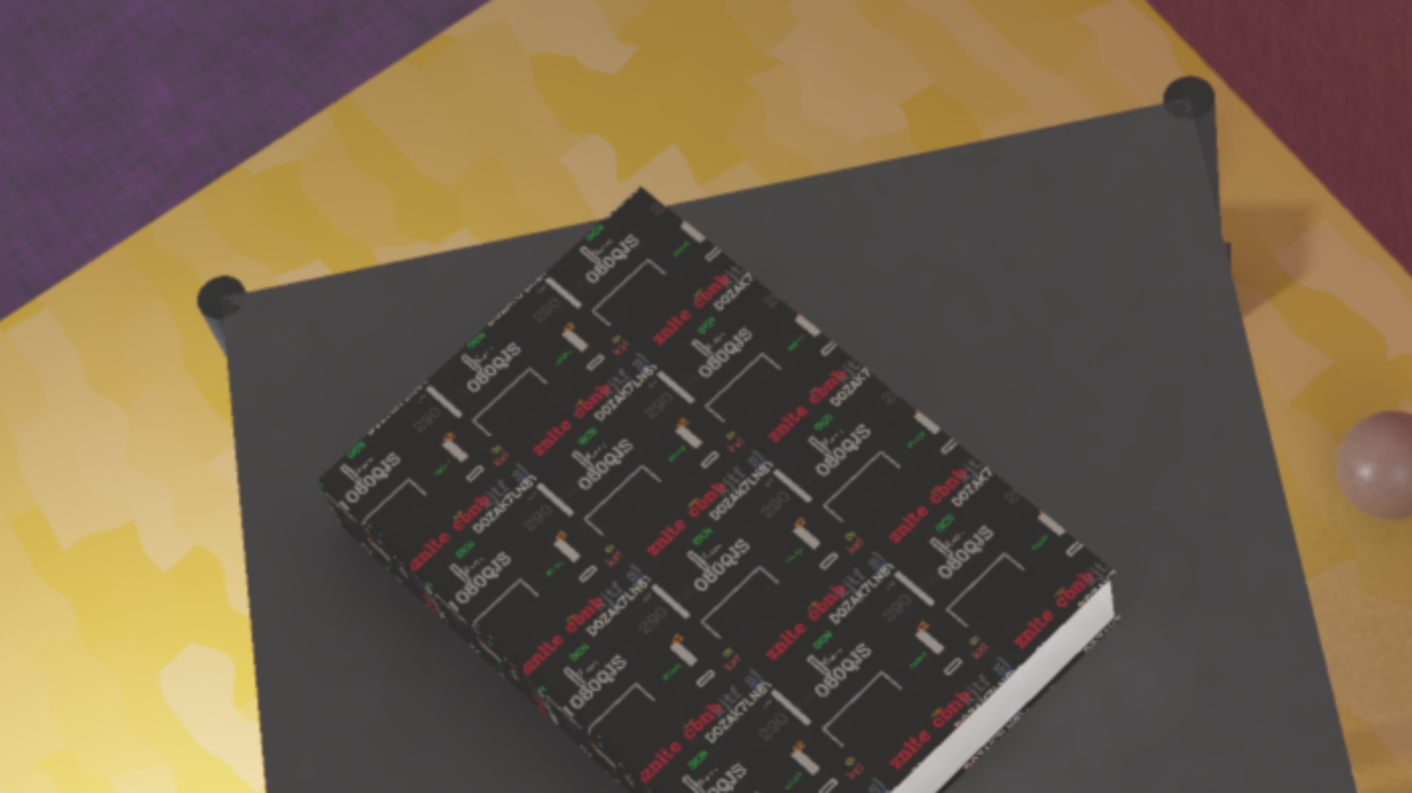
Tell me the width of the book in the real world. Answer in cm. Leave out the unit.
15.6
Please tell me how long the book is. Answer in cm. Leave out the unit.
22.4
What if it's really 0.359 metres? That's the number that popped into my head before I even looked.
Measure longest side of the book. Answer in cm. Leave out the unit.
22.4
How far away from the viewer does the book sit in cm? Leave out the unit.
113
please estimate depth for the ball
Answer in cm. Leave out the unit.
177.1
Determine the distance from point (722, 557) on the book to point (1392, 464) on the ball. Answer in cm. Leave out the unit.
73.4
